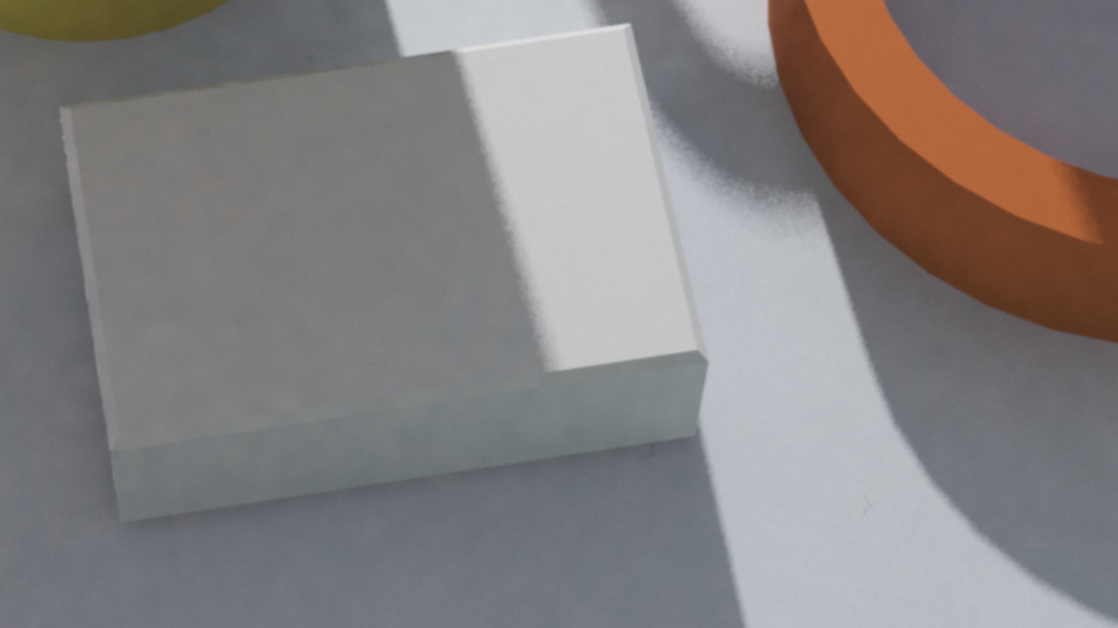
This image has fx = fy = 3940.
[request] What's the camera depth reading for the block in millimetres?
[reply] It's roughly 460 mm from the lens.
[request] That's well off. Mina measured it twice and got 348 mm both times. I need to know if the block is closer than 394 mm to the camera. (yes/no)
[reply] yes
